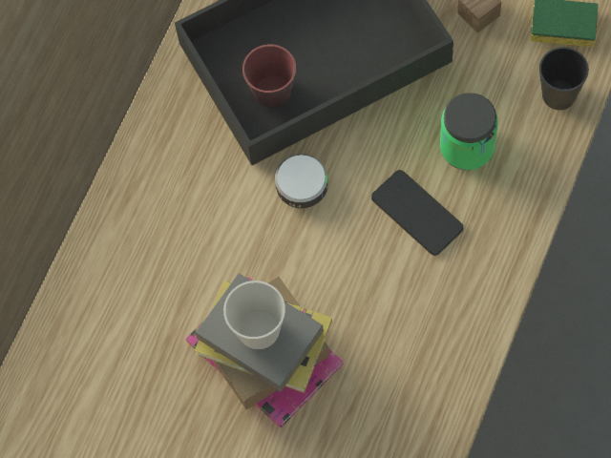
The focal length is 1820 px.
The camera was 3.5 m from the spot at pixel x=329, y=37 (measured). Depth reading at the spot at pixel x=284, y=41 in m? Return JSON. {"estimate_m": 3.5}
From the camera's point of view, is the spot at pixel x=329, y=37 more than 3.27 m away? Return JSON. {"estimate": true}
